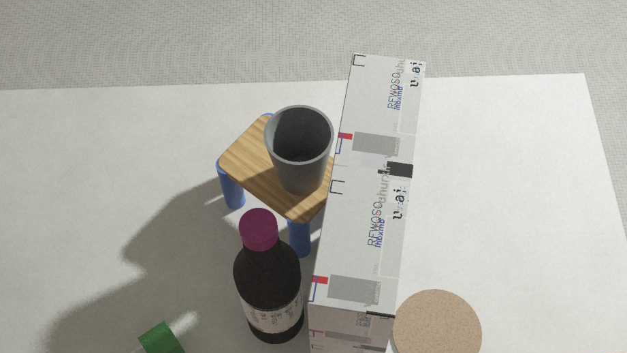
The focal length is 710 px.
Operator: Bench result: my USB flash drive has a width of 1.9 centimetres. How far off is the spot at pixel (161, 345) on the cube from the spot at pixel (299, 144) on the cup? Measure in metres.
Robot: 0.243 metres
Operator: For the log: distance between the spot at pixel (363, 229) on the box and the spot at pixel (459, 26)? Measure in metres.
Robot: 1.483 metres
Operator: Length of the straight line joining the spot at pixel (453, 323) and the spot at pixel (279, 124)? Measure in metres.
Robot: 0.277 metres
